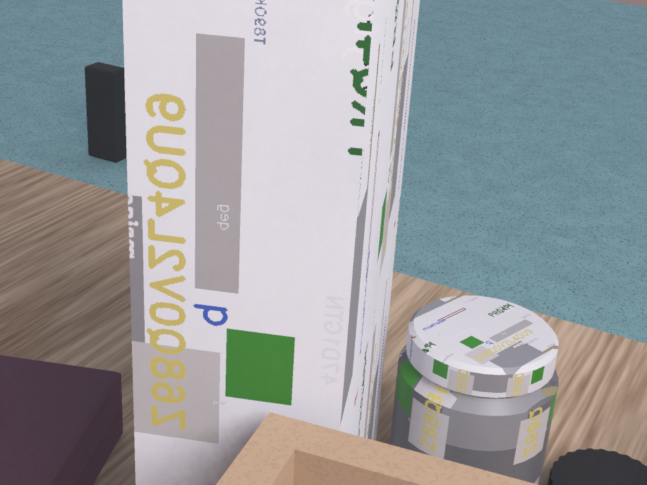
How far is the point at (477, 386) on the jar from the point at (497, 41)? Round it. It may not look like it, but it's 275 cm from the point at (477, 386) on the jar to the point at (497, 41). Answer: 275 cm
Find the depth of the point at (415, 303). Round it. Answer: 53 cm
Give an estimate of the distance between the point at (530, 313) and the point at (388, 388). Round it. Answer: 11 cm
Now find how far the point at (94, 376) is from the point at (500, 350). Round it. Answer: 16 cm
